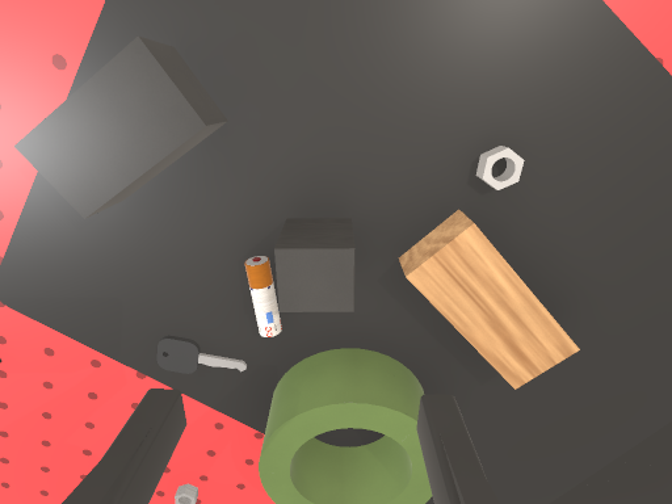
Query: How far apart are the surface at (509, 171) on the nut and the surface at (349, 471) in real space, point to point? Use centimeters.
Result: roughly 23.1 centimeters
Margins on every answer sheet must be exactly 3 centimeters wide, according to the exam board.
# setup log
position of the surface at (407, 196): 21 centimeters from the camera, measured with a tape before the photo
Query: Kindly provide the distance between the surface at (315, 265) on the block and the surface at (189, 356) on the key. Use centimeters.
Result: roughly 13.6 centimeters
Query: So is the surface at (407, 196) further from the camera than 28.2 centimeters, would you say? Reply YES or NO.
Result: NO
